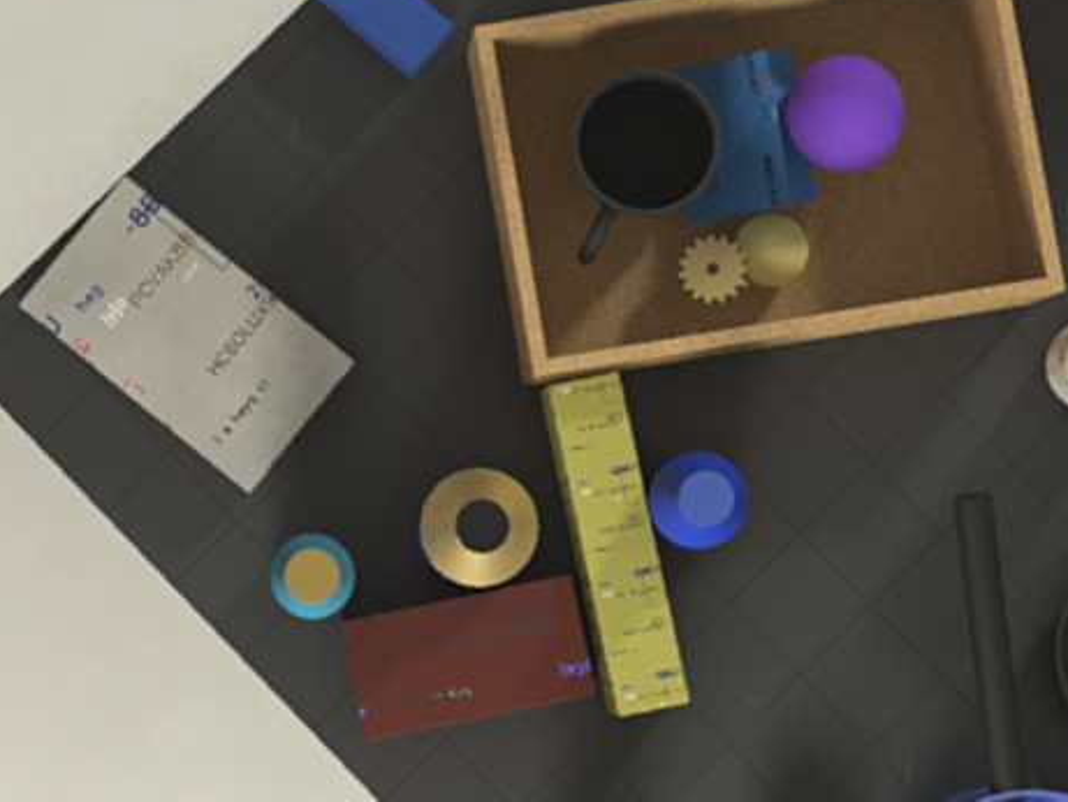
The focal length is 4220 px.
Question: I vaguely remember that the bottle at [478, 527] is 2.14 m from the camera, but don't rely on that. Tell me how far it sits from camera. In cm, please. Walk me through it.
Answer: Physical span ≈ 6.6 cm
Endpoints: (418, 527), (536, 527)
Span in pixels = 536 − 418 = 118 px
Distance = focal length × physical span / span in pixels = 4220 × 6.6 / 118 = 236.0 cm
